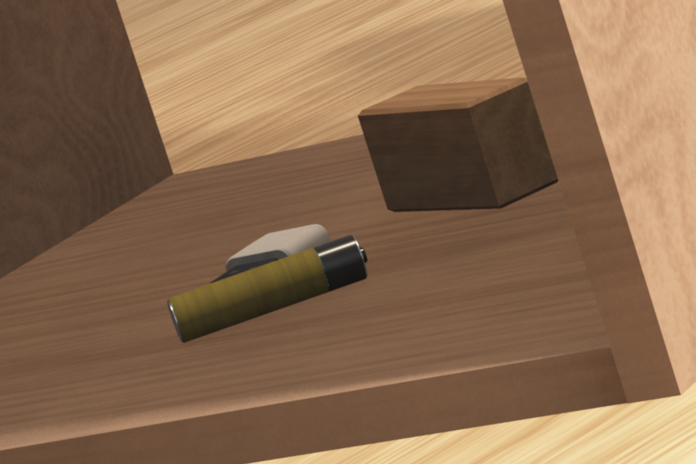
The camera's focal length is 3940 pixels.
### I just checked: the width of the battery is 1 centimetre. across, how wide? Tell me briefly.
1 centimetre wide.

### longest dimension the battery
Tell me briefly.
4.4 centimetres end to end.

